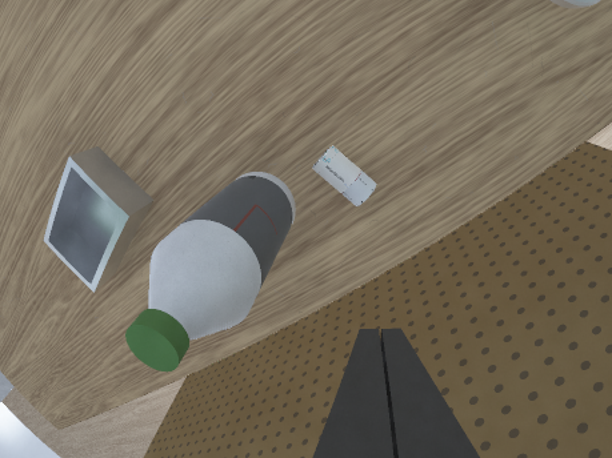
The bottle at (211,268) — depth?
Approx. 17.9 centimetres
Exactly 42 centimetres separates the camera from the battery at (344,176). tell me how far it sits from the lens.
42 centimetres
